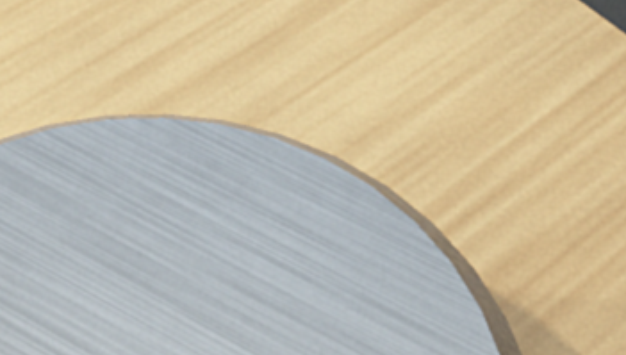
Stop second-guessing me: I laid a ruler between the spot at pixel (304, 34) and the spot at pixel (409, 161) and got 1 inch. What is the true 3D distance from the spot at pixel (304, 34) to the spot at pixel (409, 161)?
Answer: 1 inch.
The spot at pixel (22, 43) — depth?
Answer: 8 inches.
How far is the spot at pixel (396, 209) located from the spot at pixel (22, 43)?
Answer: 3 inches.
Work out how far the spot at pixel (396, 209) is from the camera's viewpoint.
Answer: 6 inches.
